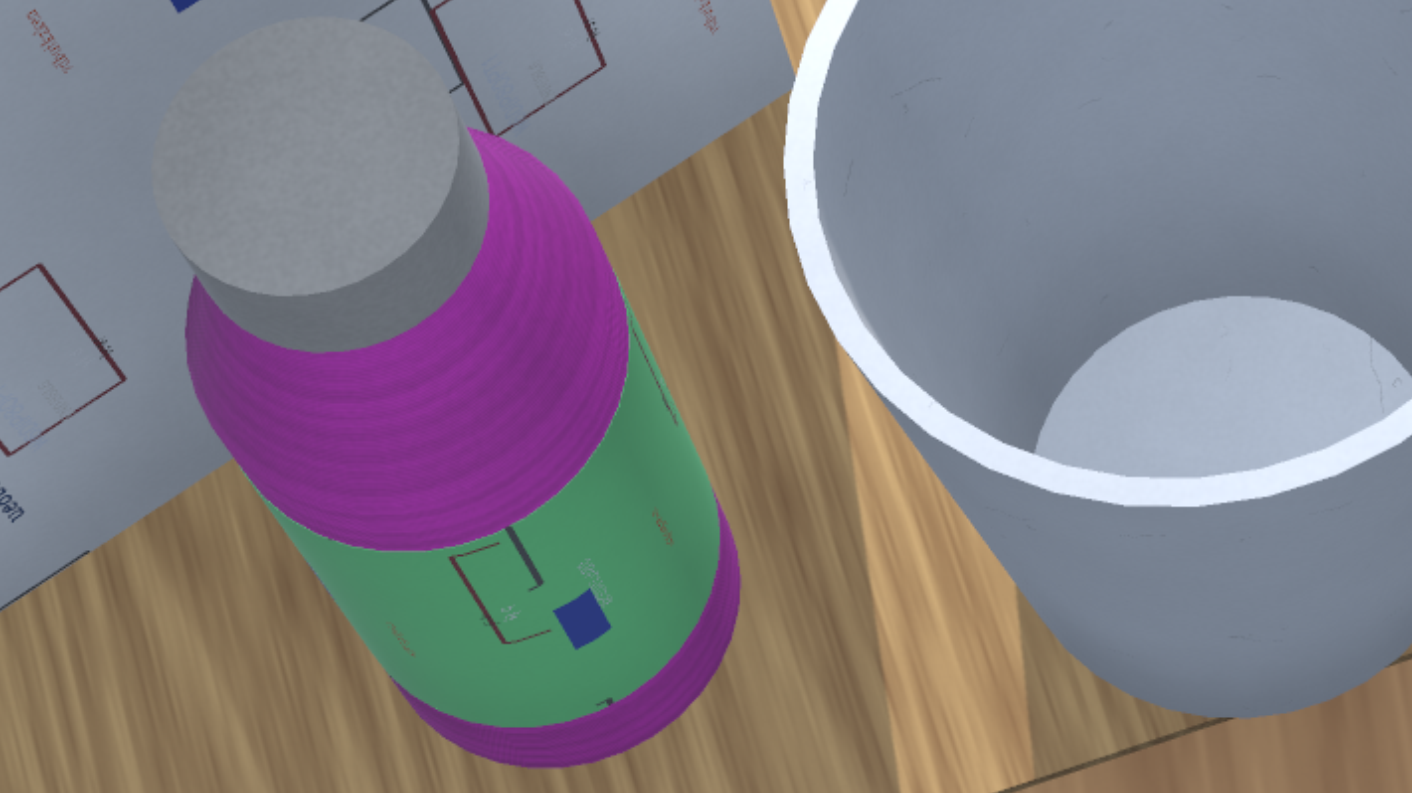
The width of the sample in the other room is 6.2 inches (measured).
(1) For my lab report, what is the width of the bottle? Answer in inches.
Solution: 1.7
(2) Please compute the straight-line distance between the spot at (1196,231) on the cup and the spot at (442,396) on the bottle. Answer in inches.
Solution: 4.5
